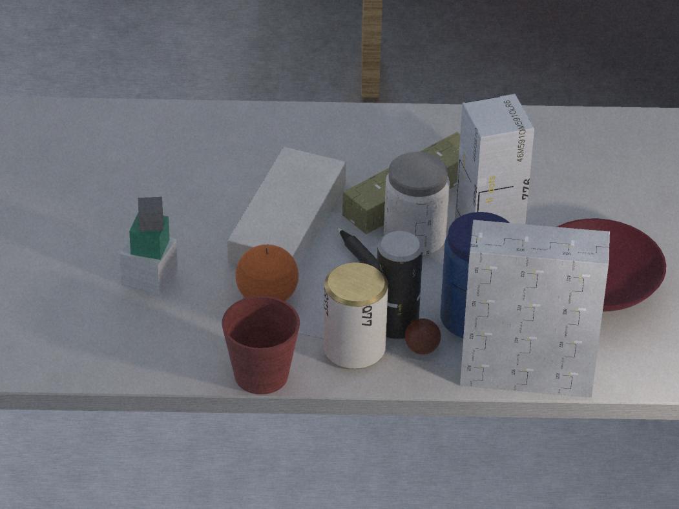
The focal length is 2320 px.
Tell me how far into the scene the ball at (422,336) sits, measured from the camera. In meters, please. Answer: 2.73
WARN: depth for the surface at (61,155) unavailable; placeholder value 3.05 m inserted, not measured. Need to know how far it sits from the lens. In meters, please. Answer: 3.02
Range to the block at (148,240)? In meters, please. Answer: 2.78
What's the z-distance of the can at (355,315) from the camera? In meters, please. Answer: 2.67
